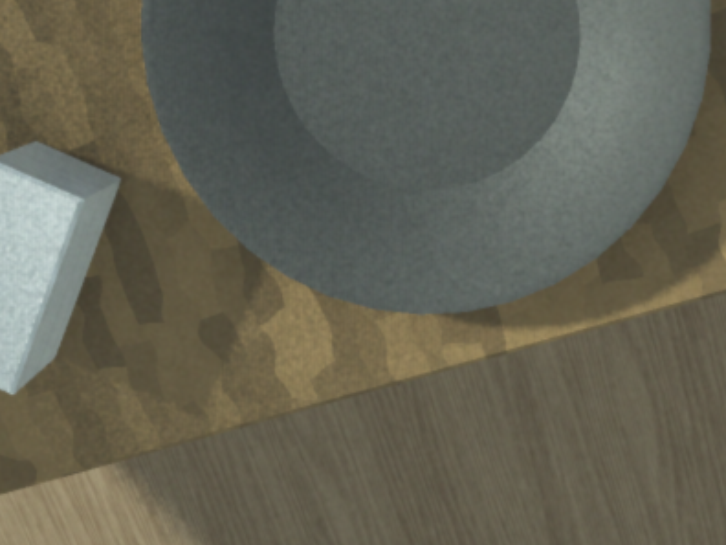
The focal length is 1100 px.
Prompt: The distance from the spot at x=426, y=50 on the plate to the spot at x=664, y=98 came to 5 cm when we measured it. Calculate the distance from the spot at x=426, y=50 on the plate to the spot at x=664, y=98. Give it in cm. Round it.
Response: 5

